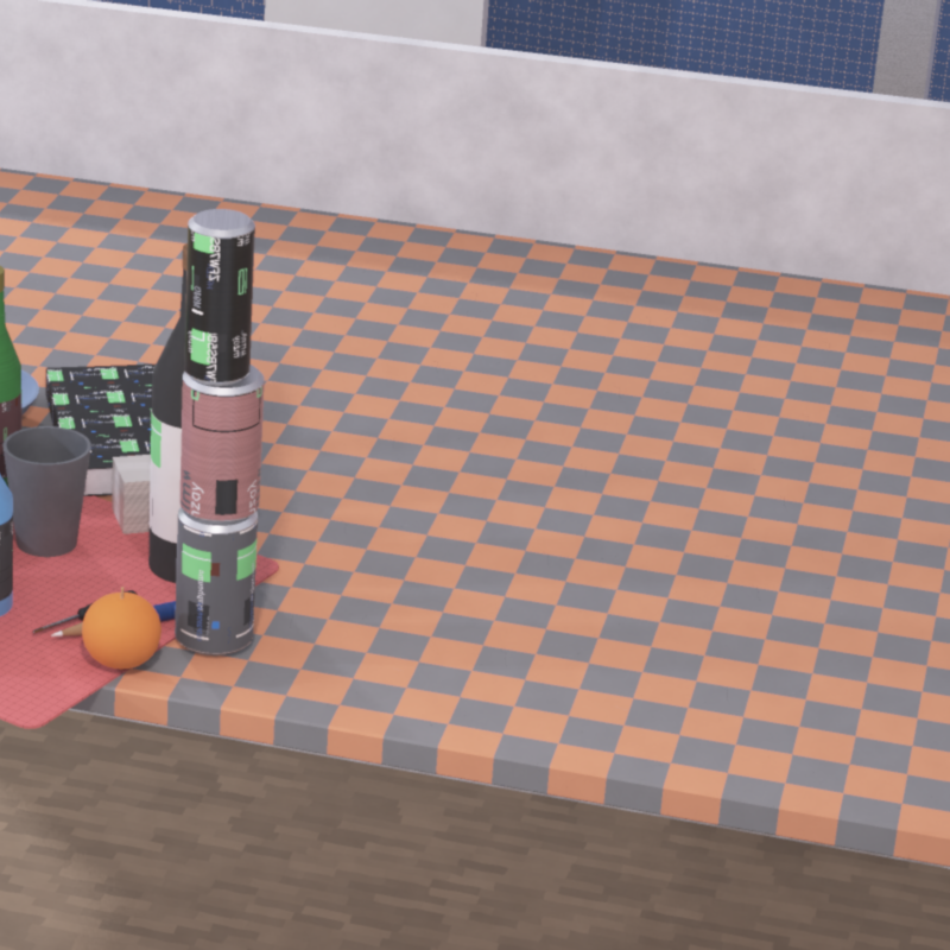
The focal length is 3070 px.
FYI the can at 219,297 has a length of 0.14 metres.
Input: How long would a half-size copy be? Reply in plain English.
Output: That would be 0.07 metres.
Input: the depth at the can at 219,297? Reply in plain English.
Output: The depth of the can at 219,297 is 2.4 metres.
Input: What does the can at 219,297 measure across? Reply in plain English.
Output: The span of the can at 219,297 from edge to edge is 0.05 metres.
